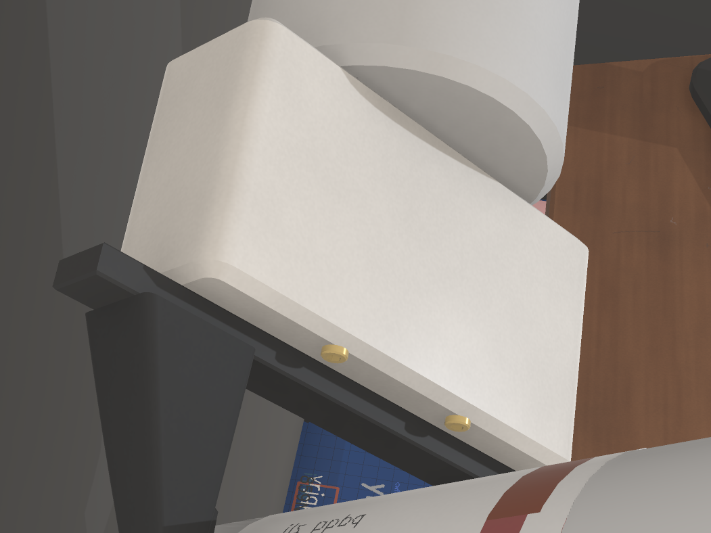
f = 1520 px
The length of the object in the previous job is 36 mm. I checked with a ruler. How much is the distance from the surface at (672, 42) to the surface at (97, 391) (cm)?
45.8cm
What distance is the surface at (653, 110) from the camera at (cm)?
76.2cm
